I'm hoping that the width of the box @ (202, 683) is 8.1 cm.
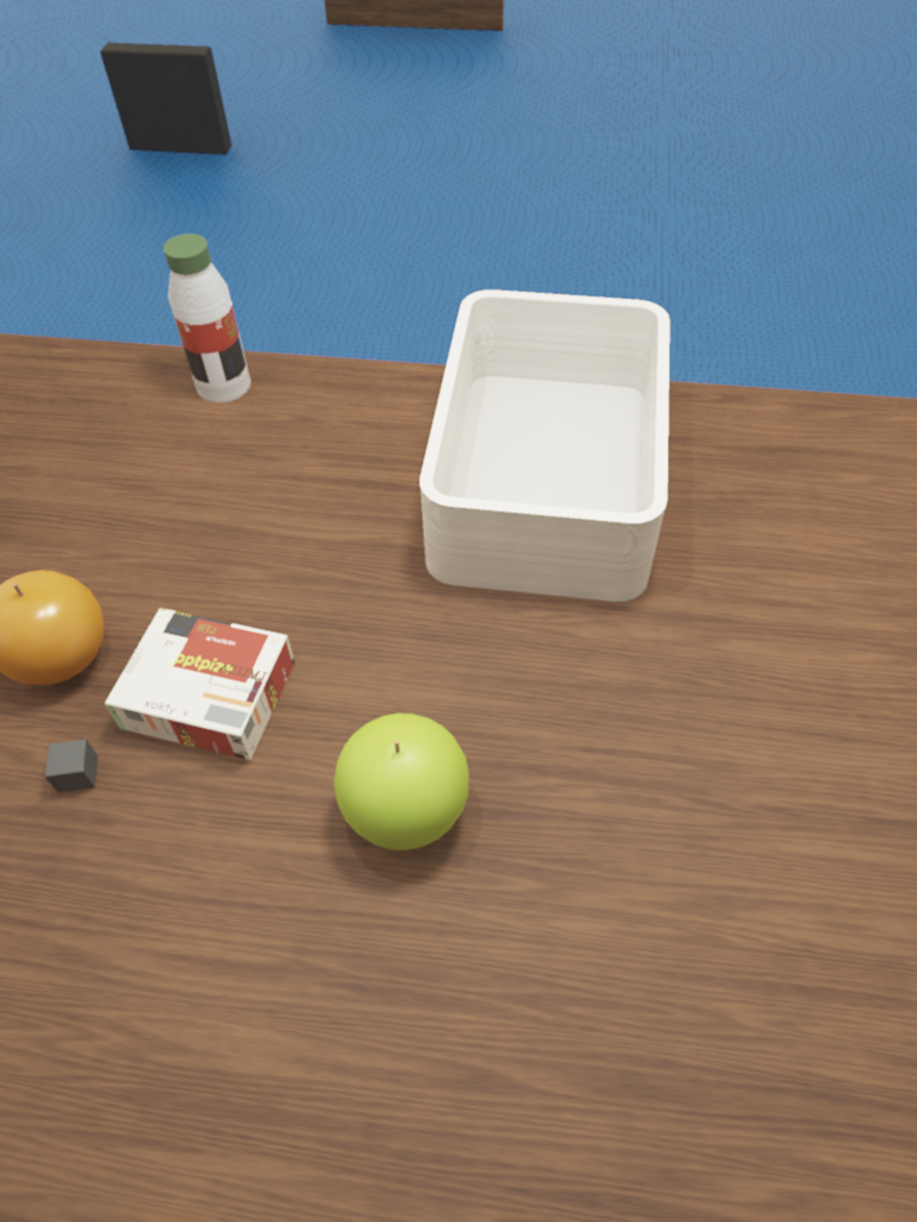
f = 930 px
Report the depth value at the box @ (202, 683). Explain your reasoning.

Physical size ~ 8.9 cm
Endpoints: (128, 663), (277, 700)
Size in the image = sqrt((277 - 128)**2 + (700 - 663)**2) = 154 px
Distance from the camera = focal length * physical size / size in the image = 930 * 8.9 / 154 = 53.7 cm
